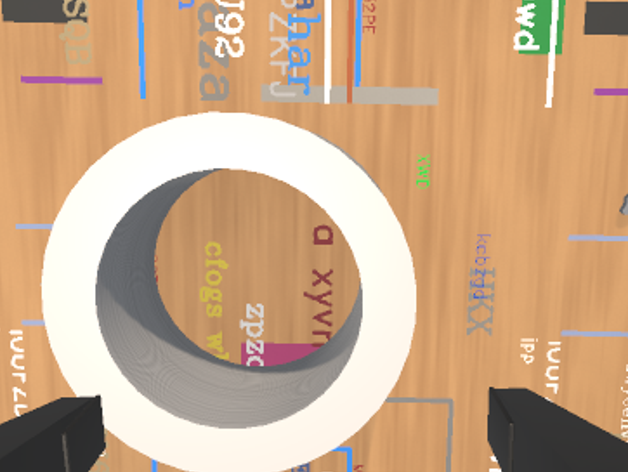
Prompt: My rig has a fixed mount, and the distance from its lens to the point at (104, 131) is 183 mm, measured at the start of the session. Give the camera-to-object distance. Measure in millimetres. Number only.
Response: 183

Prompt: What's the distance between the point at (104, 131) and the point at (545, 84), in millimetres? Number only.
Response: 138

